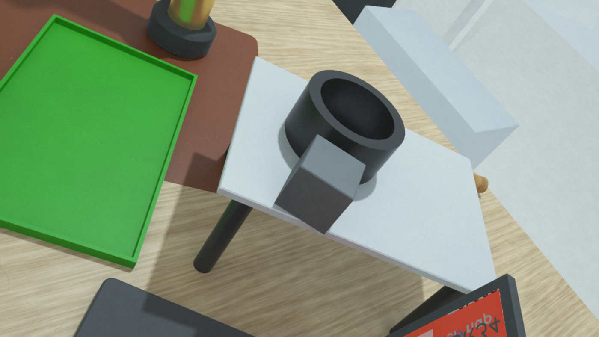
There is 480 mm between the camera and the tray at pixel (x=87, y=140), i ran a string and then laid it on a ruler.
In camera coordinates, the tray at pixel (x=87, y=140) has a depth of 480 mm.
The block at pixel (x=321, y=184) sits 358 mm from the camera.
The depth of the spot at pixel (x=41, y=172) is 437 mm.
